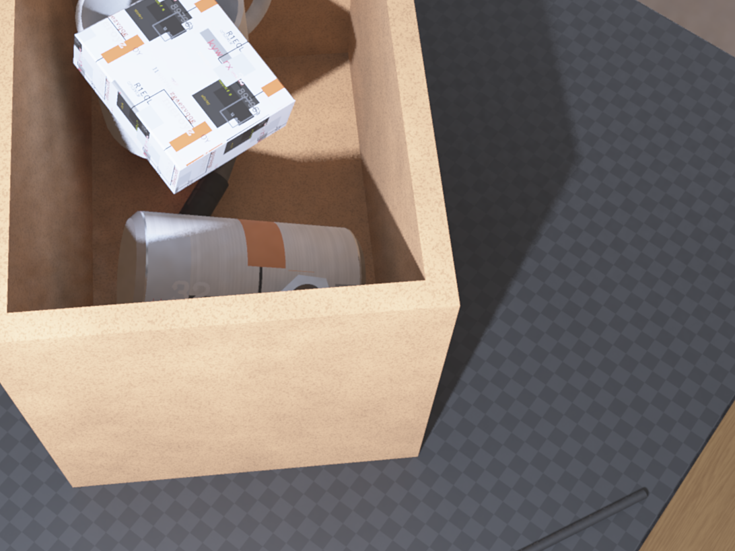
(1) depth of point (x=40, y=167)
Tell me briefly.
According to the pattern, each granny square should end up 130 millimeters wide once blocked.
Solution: 585 millimeters, roughly.
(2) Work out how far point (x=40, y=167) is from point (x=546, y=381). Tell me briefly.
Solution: Somewhere around 324 millimeters.
